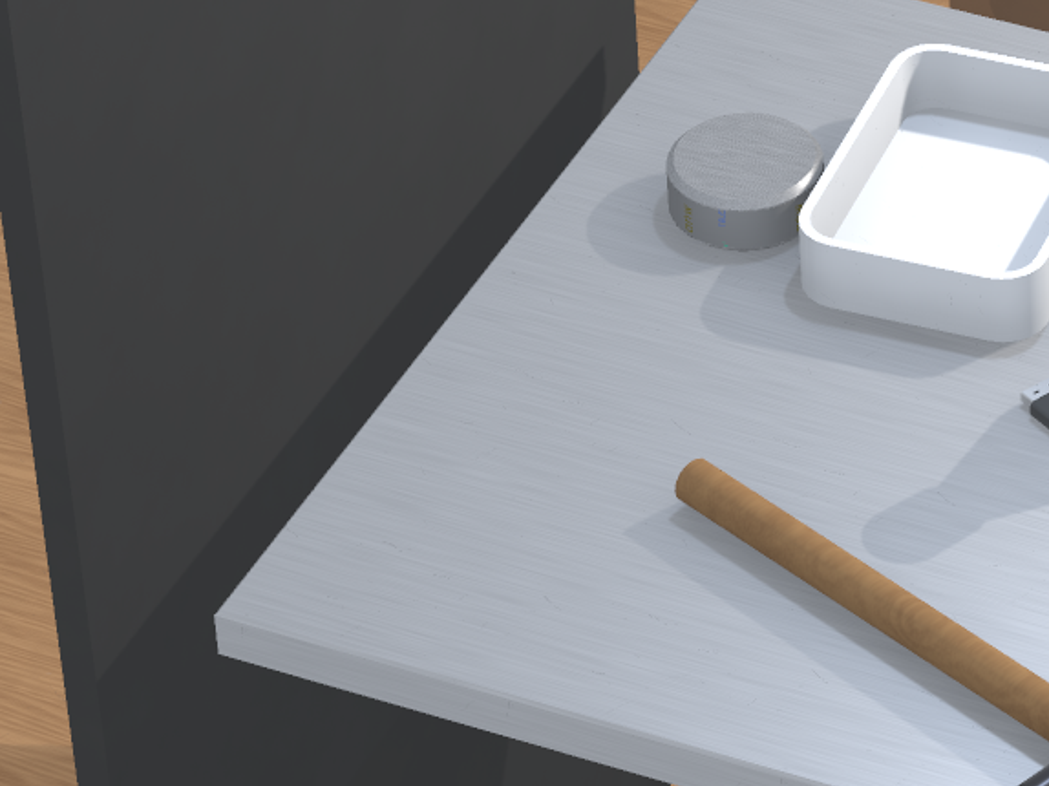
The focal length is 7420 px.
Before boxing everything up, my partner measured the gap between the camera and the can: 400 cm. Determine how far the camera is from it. 400 cm
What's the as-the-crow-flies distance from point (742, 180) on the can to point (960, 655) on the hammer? 39 cm
